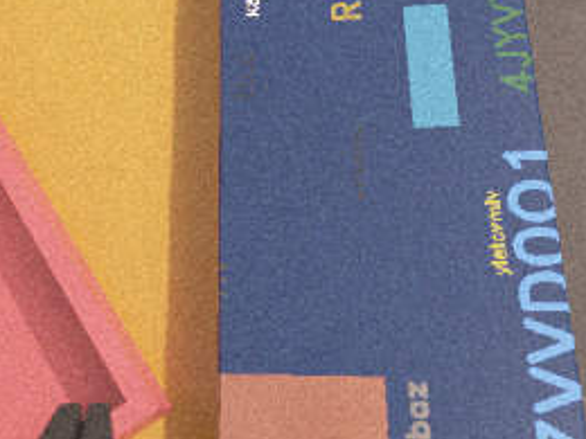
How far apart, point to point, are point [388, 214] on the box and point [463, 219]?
0.018 m.
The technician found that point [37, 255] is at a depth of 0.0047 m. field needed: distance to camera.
That 0.0047 m doesn't fit this picture. I'd estimate 0.21 m.
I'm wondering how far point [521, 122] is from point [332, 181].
0.049 m.
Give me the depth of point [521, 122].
0.196 m.
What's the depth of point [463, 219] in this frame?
0.191 m.
